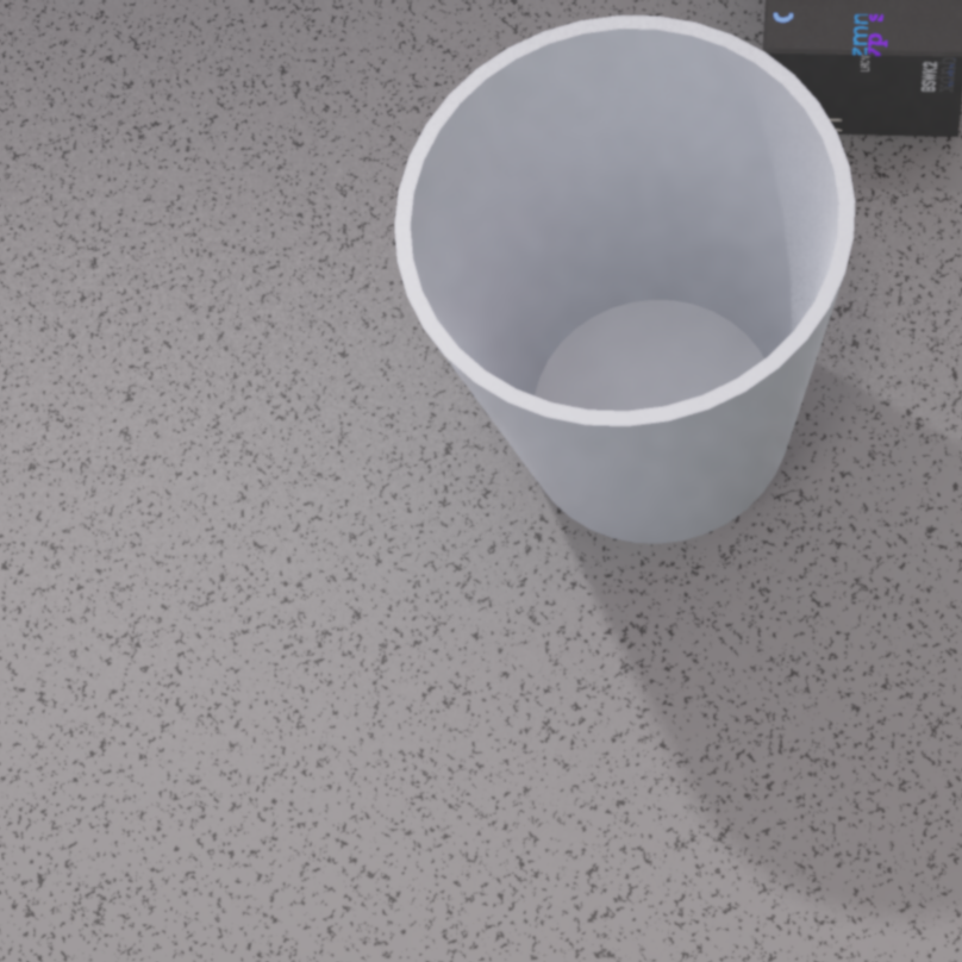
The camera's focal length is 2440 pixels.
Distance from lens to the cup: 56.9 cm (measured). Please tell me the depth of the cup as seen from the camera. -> 56.9 cm
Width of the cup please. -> 8.9 cm
